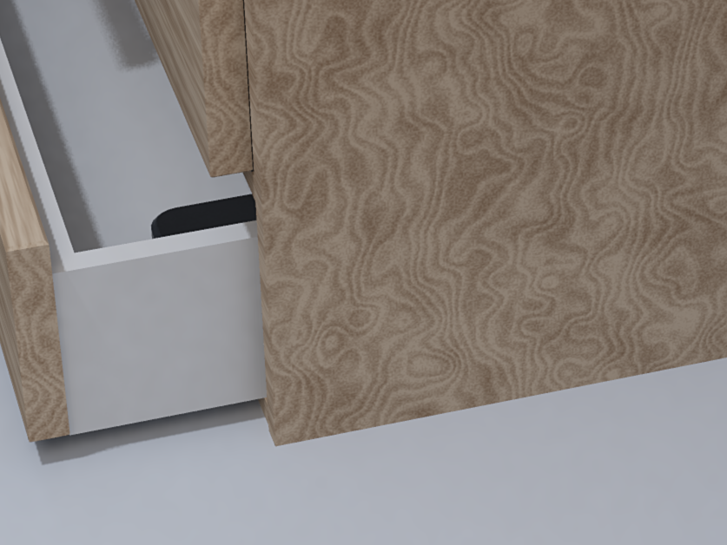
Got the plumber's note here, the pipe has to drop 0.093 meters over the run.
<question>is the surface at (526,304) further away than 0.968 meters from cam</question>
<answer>nope</answer>
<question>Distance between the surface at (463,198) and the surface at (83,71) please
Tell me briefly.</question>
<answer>0.227 meters</answer>
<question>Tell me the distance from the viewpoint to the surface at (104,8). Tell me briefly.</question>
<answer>About 1.006 meters from the camera.</answer>
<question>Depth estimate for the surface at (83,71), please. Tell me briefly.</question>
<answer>It's about 0.971 meters away.</answer>
